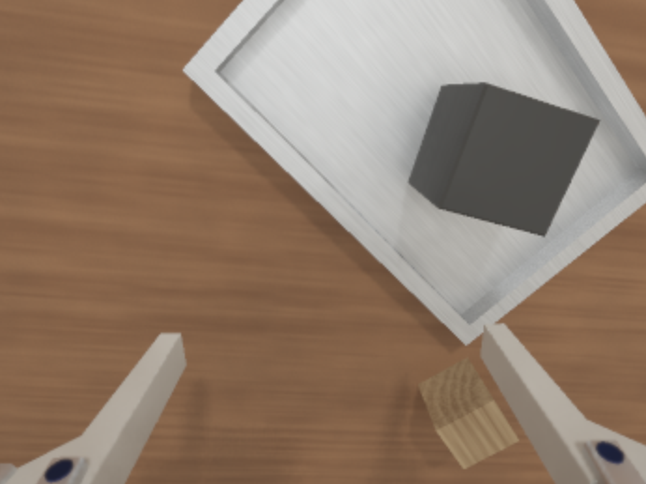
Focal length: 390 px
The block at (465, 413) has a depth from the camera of 7.1 inches.
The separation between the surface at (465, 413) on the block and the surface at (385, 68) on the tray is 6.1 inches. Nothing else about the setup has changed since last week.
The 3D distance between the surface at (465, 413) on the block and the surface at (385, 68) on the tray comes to 6.1 inches.
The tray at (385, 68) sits 5.8 inches from the camera.
